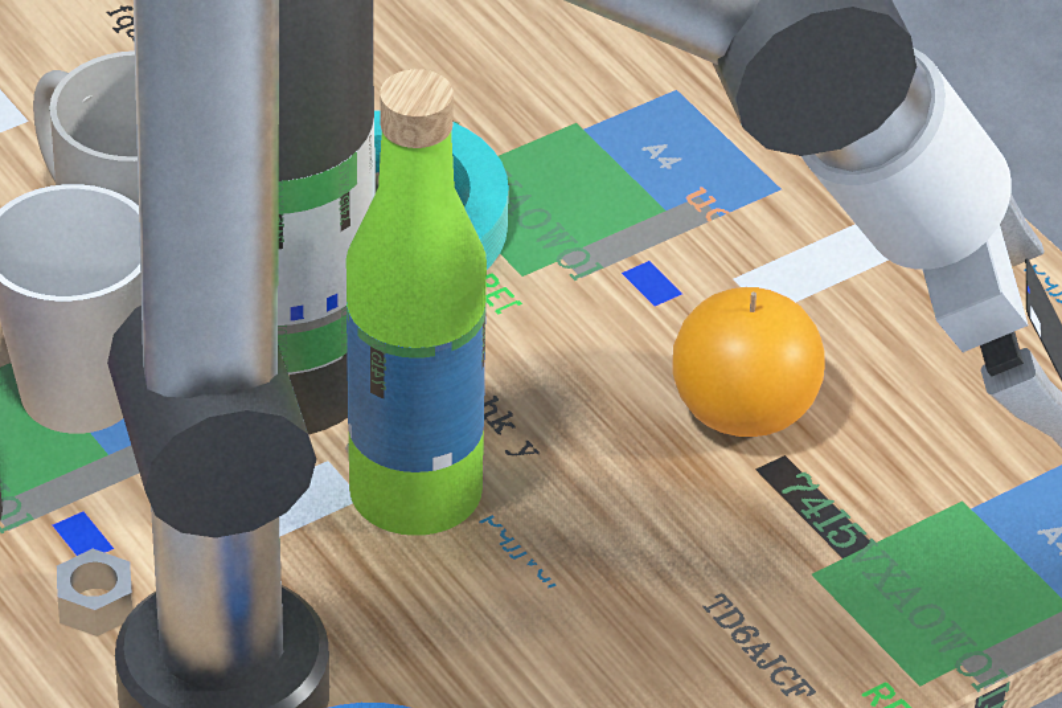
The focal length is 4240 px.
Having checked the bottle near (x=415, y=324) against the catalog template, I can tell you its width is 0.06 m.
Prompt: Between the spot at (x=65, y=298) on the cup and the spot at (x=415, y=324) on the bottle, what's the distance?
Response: 0.17 m

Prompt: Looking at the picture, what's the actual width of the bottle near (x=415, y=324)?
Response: 0.06 m

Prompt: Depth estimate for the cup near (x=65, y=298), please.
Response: 1.88 m

